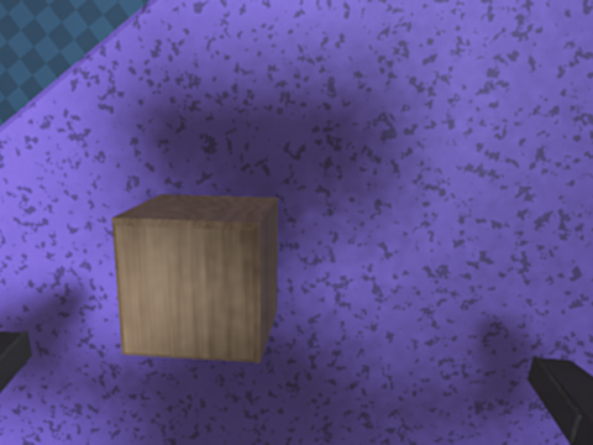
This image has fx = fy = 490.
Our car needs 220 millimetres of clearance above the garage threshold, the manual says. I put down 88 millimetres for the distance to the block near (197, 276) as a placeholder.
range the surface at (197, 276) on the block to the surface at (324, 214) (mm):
43
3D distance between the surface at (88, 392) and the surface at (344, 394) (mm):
81
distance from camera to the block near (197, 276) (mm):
107
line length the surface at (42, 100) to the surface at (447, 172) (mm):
112
